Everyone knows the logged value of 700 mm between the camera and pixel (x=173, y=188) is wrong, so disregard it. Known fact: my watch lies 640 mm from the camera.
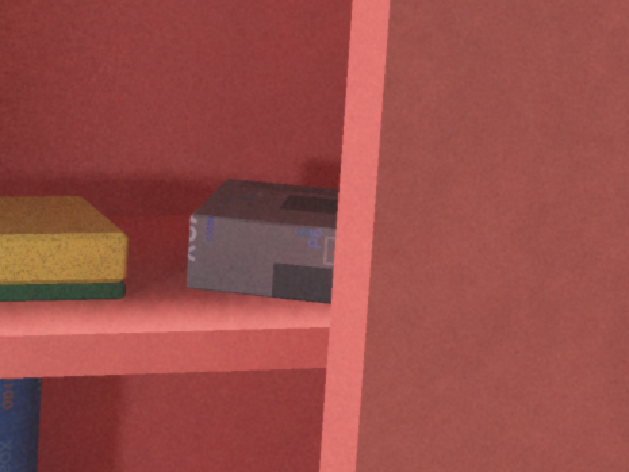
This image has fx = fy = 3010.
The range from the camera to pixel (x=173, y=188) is 1224 mm.
